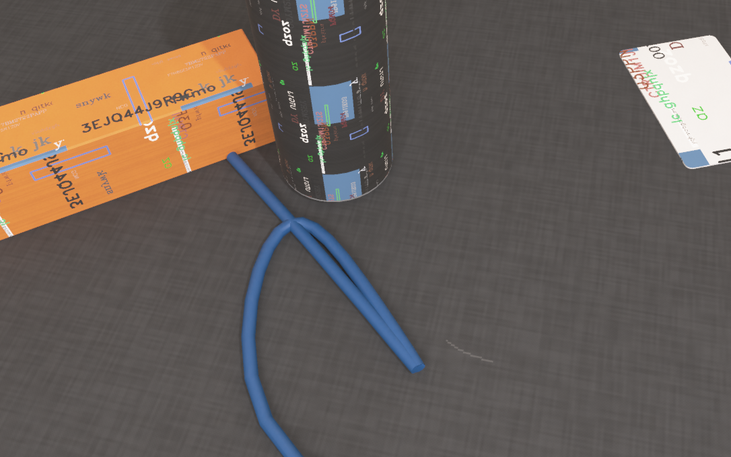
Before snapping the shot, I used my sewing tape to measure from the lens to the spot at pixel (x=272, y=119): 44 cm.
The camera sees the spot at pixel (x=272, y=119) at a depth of 44 cm.
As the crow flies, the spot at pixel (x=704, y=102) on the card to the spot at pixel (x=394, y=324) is 26 cm.
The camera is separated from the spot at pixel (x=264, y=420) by 38 cm.
